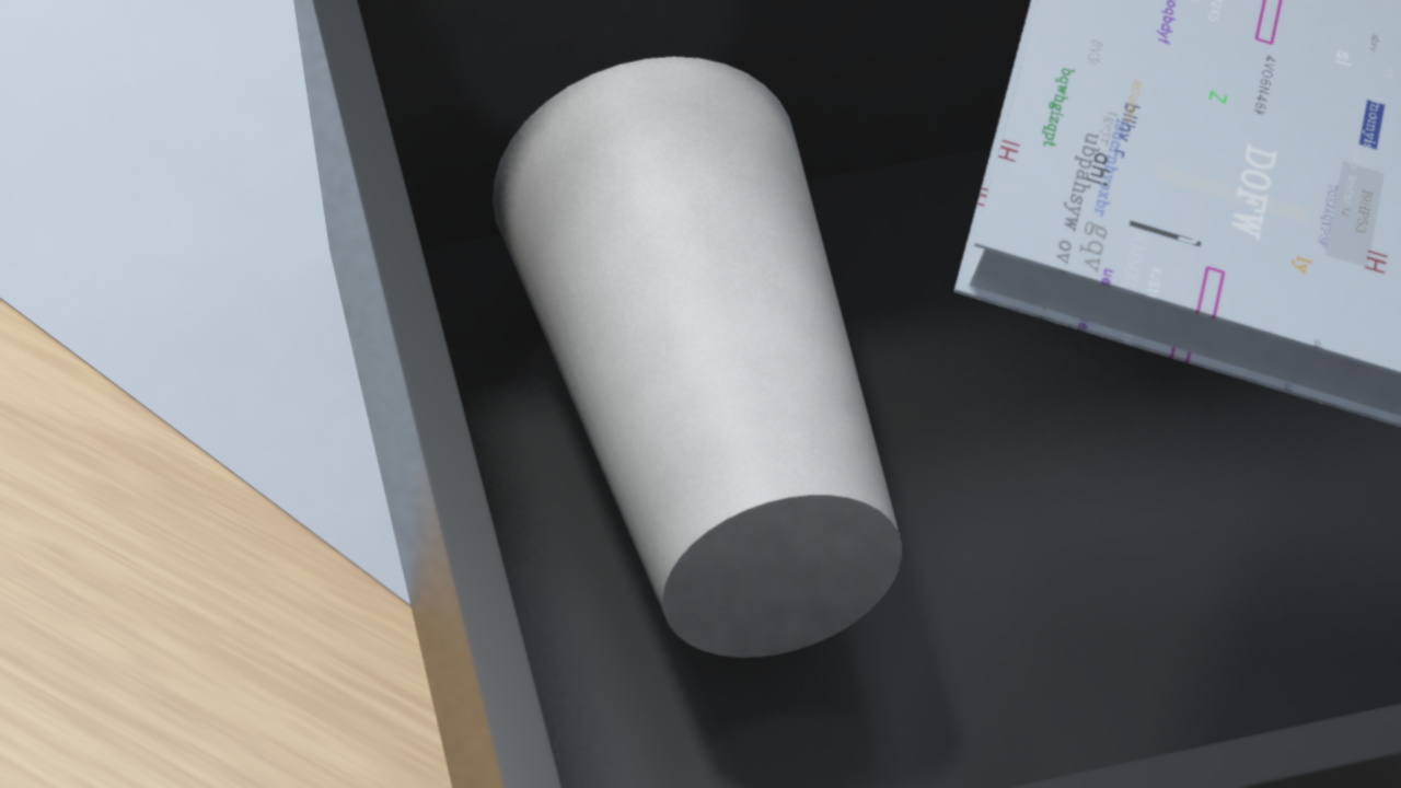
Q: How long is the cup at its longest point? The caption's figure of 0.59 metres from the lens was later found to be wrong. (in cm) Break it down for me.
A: Depth ≈ 55.6 cm
Edges: (600, 72), (840, 630)
Apparent size = √((840 − 600)² + (630 − 72)²) = 607 px
Focal length ≈ 2830 px
Real size = depth × apparent size ÷ focal length = 55.6 × 607 ÷ 2830 = 11.9 cm
